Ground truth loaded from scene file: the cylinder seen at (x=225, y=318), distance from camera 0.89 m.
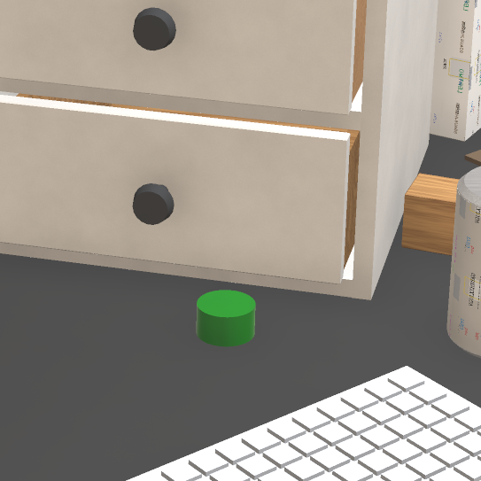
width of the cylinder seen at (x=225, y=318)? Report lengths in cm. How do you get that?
Depth ≈ 89.0 cm (as stated)
Endpoints: (197, 318), (254, 318)
Apparent size = 254 - 197 = 57 px
Focal length ≈ 1920 px
Real size = depth * apparent size / focal length = 89.0 * 57 / 1920 = 2.6 cm
